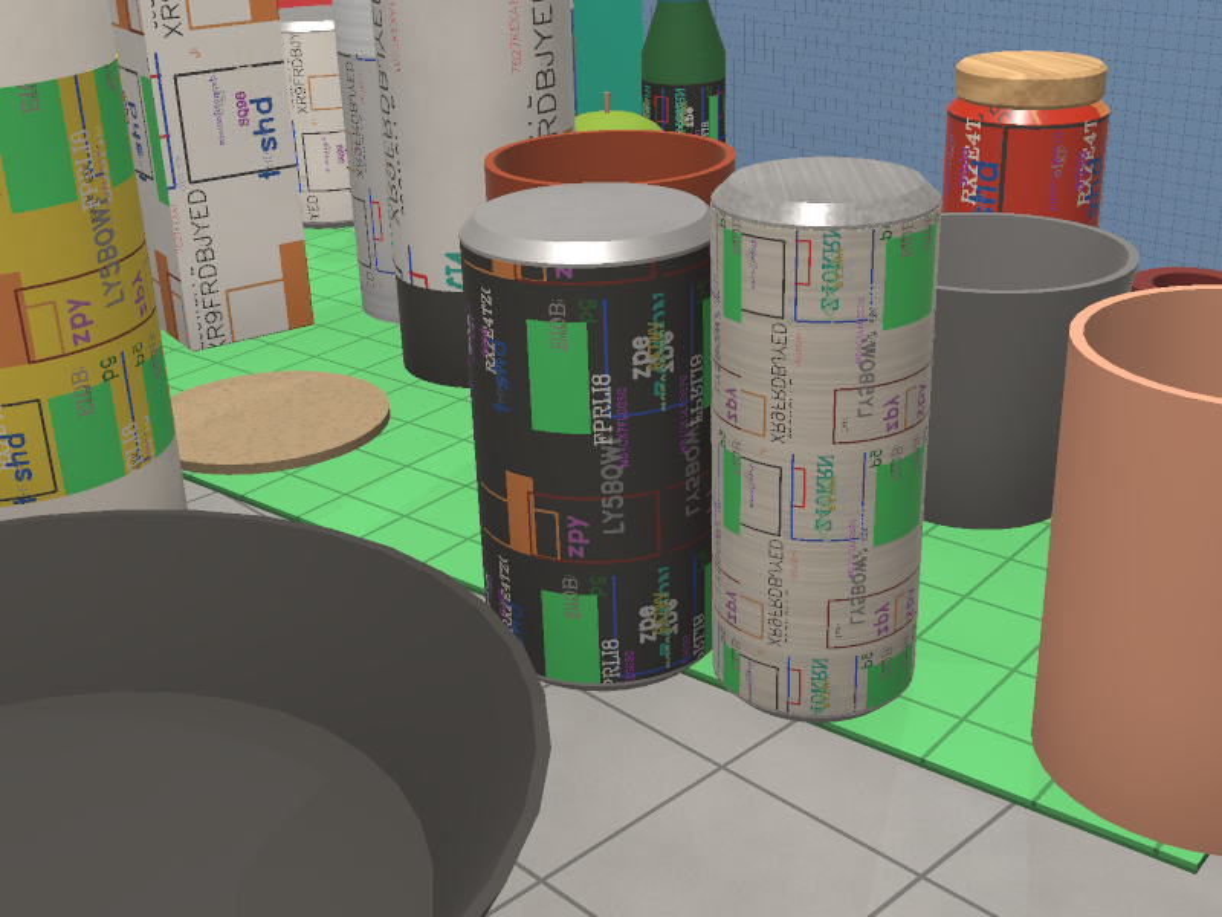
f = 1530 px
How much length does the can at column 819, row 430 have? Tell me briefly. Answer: Probably 5.5 inches.
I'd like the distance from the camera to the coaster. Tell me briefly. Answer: Somewhere near 22.7 inches.
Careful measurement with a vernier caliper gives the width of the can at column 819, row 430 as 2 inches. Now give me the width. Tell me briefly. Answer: 2 inches
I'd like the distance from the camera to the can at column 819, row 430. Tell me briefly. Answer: The camera is 13.8 inches from the can at column 819, row 430.
